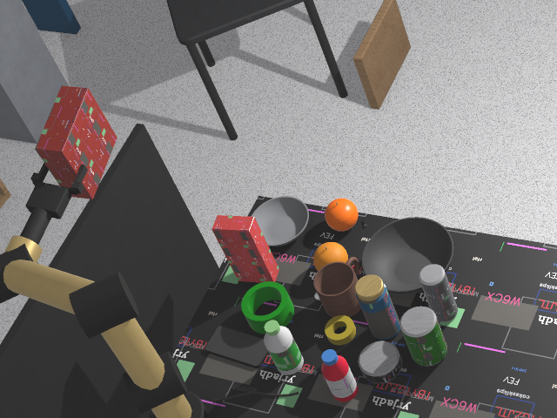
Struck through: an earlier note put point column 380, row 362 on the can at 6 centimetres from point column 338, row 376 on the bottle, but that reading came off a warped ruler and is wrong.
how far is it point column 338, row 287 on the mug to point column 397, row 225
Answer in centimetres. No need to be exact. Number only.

18

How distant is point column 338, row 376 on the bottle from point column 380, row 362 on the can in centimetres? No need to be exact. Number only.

10

